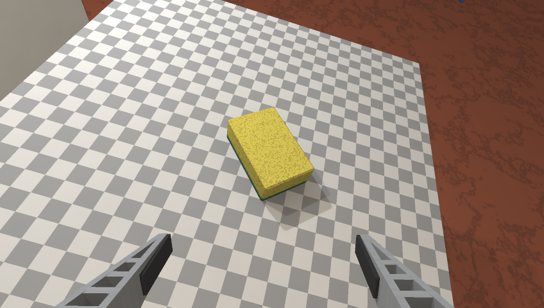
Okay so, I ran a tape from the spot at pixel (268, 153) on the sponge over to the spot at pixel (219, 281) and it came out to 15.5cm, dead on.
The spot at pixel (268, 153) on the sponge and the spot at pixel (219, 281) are 15.5cm apart.
